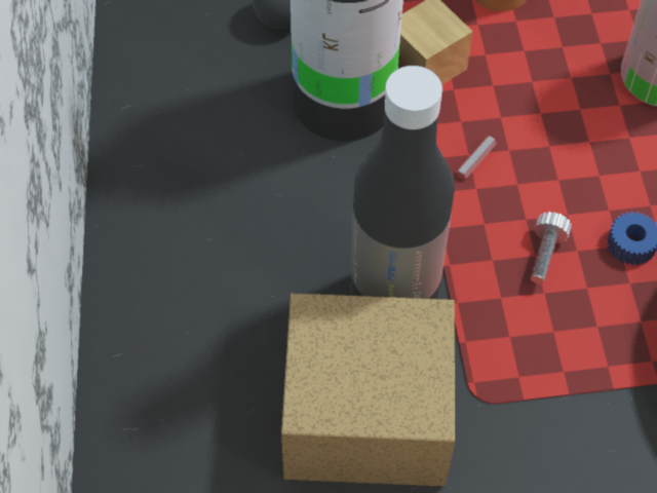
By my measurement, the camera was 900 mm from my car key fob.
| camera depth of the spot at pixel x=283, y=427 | 794 mm. |
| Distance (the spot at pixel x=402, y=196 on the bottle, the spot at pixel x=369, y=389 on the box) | 120 mm. |
